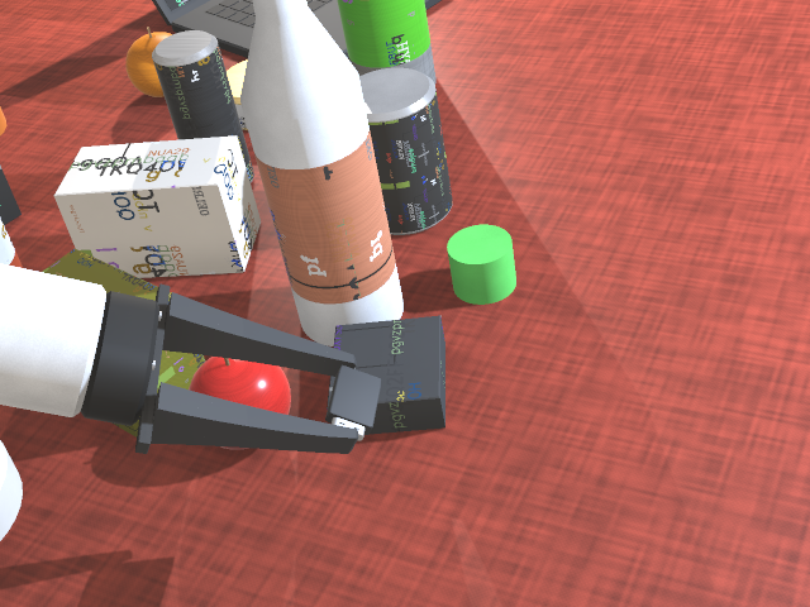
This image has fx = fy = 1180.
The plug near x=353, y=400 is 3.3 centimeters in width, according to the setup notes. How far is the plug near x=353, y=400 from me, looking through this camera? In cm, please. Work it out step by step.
Actual size = 3.3 cm (your figure)
Edges: (331, 398), (375, 409)
Size in the image = sqrt((375 - 331)**2 + (409 - 398)**2) = 45 px
Depth = focal length * actual size / size in the image = 1180 * 3.3 / 45 = 86.5 cm
